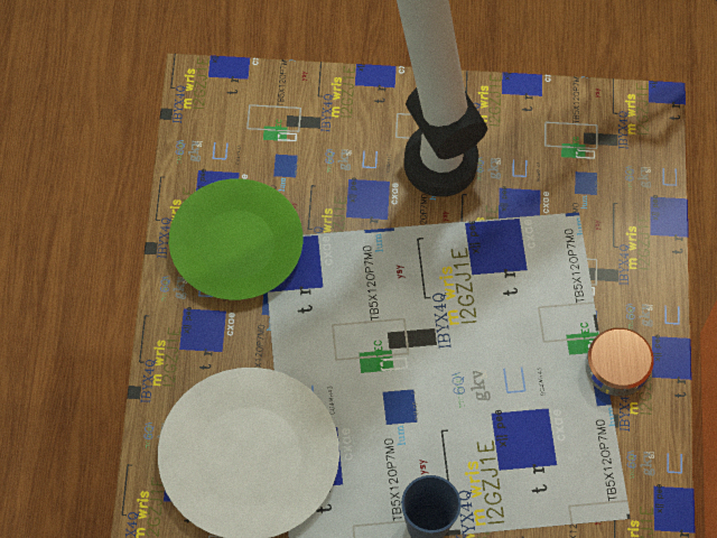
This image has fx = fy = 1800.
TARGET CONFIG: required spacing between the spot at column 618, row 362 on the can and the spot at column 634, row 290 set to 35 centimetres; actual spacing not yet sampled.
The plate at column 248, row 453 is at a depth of 228 centimetres.
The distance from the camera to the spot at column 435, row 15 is 202 centimetres.
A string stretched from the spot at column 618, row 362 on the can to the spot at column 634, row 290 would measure 13 centimetres.
